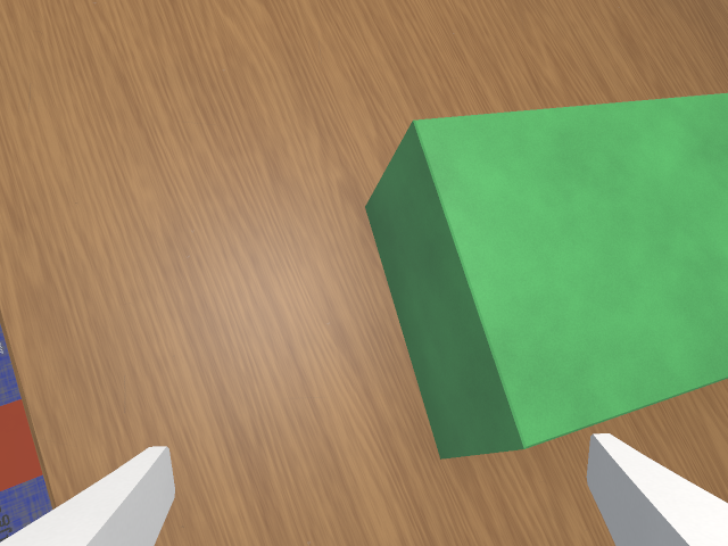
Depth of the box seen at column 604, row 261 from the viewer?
25.6 cm.

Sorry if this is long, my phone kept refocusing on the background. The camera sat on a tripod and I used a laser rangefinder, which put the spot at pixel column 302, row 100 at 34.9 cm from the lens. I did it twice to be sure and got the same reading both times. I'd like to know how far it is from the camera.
34.9 cm.

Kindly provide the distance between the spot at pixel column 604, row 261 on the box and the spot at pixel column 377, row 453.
14.6 cm.

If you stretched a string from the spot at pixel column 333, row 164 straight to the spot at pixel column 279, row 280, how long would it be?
8.1 cm.

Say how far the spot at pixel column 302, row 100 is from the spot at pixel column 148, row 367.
18 cm.

